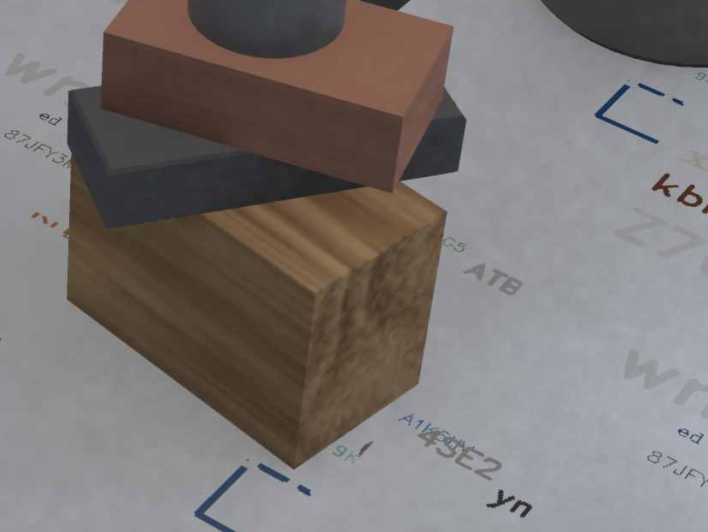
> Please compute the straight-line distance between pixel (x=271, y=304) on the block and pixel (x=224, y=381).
1.4 in
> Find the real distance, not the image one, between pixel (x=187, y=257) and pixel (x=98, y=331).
1.9 in
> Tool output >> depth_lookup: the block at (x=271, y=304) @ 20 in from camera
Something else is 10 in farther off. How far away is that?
30 in
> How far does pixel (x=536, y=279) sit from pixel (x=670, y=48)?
4.2 in
